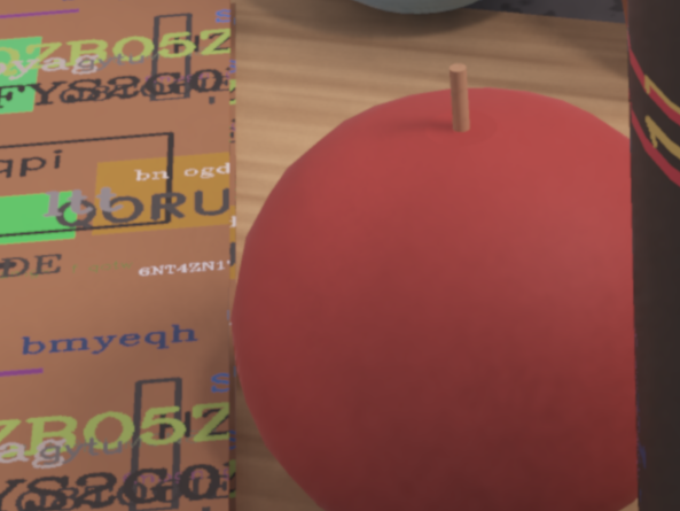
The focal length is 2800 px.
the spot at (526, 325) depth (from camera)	39.9 centimetres
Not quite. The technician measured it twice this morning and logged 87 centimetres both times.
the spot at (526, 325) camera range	87 centimetres
